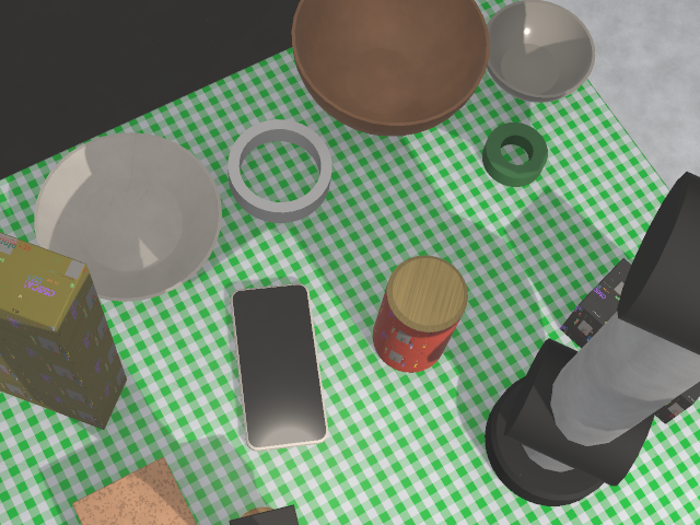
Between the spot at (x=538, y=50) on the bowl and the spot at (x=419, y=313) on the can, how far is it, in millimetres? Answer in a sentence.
The spot at (x=419, y=313) on the can and the spot at (x=538, y=50) on the bowl are 377 millimeters apart.
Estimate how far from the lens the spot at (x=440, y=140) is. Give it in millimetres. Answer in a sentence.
The distance between the lens and the spot at (x=440, y=140) is 1106 millimeters.
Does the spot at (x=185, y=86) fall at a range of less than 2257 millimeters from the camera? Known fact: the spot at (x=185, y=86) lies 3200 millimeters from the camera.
No
